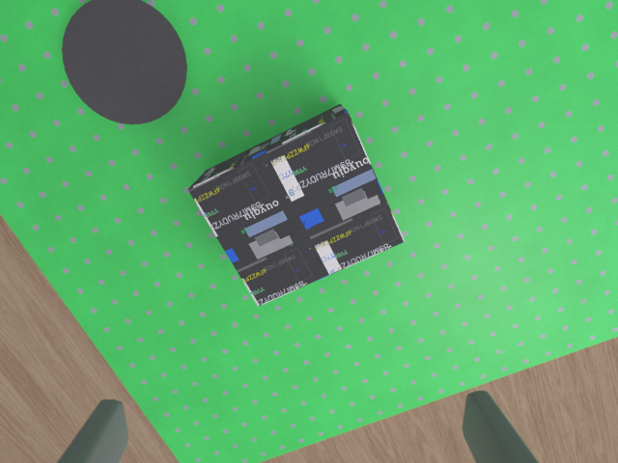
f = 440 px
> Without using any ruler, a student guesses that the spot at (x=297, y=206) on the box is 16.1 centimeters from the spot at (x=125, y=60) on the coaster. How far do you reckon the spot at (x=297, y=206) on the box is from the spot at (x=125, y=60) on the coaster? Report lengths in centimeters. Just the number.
18.1
